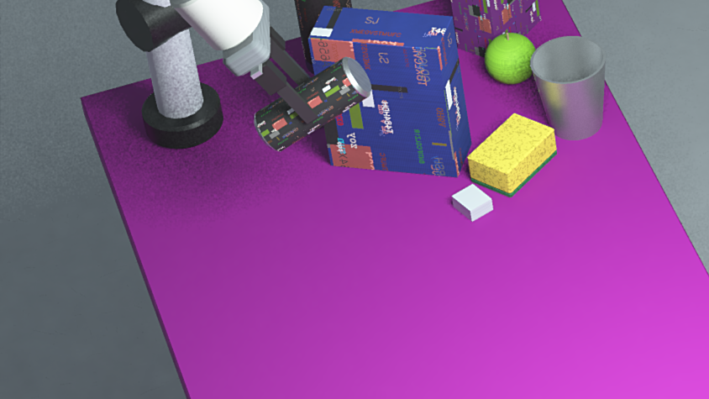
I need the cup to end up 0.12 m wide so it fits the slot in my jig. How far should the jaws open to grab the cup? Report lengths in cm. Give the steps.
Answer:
Distance ~ 481.4 cm
Edges: (538, 88), (603, 88)
Span in the image = 603 - 538 = 65 px
Focal length ~ 4070 px
Real span = distance * span in the image / focal length = 481.4 * 65 / 4070 = 7.7 cm
